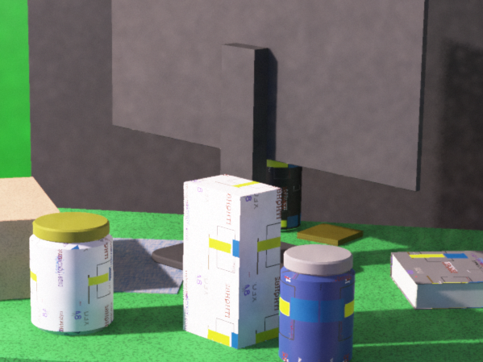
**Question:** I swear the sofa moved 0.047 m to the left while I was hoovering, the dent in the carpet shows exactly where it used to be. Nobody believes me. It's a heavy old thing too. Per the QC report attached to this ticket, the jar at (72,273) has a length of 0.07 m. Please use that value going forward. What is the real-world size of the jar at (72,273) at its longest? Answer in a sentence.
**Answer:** The overall length of the jar at (72,273) works out to 0.07 m.

